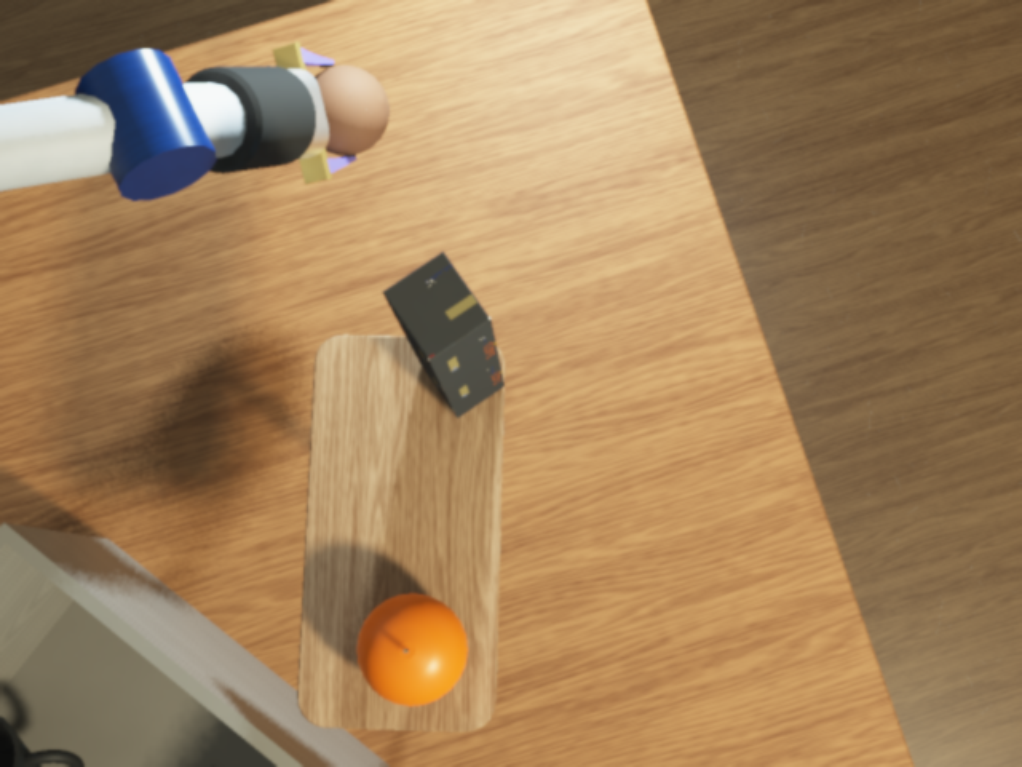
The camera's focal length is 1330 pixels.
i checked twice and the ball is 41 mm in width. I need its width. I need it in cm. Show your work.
Real size = 4.1 cm (from the question)
Answer: 4.1 cm
